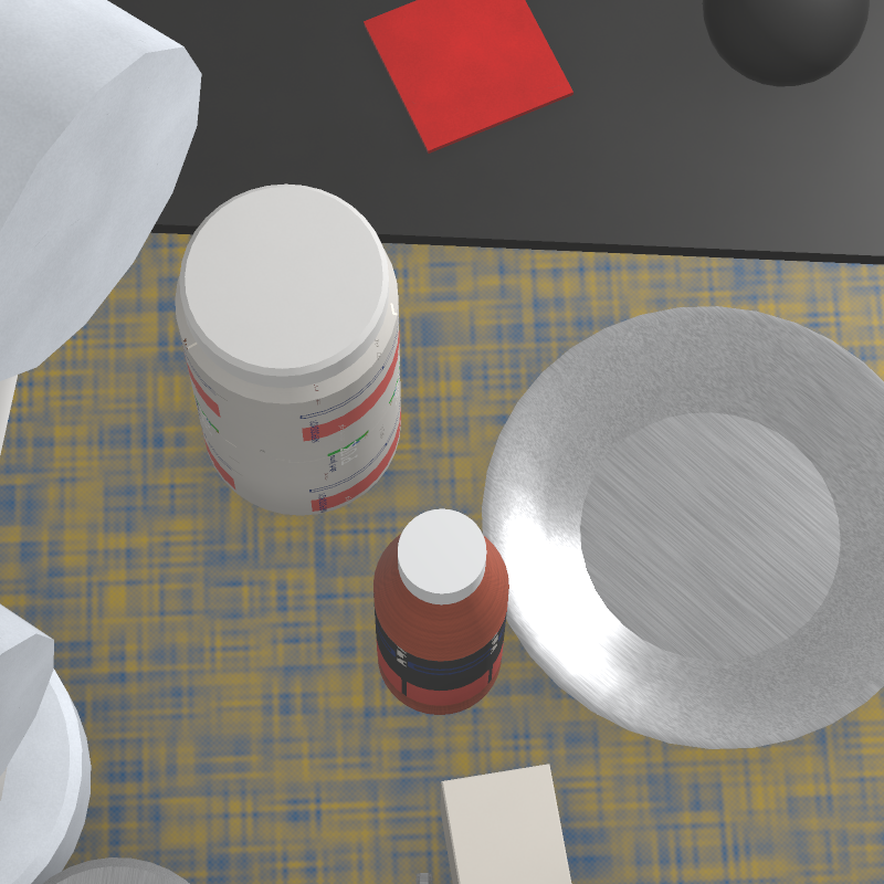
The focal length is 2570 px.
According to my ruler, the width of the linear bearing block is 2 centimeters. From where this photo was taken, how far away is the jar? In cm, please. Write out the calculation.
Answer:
Actual size ≈ 7.6 cm
Endpoints: (189, 373), (398, 325)
Apparent size = √((398 - 189)² + (373 - 325)²) = 214 px
Distance = focal length · actual size / apparent size = 2570 · 7.6 / 214 = 91.3 cm
